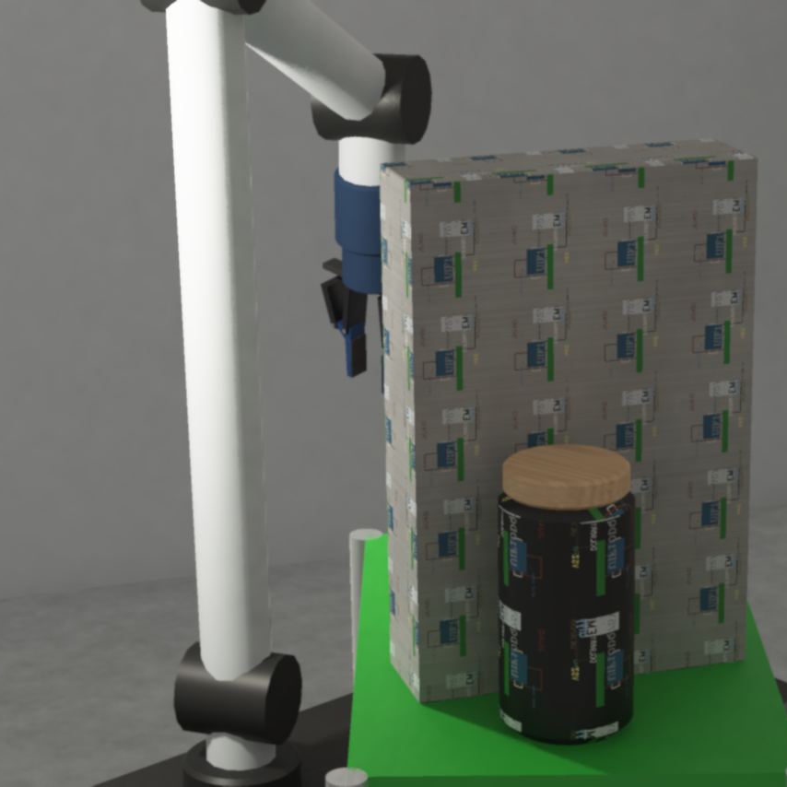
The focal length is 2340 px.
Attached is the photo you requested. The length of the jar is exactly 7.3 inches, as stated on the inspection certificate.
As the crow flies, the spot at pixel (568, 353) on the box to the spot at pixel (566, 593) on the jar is 6.2 inches.
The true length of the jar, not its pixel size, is 7.3 inches.
